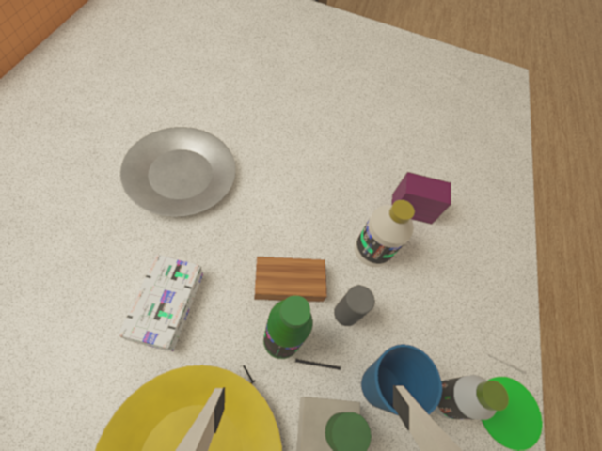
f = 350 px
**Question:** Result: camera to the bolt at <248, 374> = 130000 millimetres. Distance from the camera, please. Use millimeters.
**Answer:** 130000 millimetres can't be right. It looks like about 461 millimetres.

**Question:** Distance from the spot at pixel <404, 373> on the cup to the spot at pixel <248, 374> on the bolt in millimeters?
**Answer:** It's about 204 millimetres.

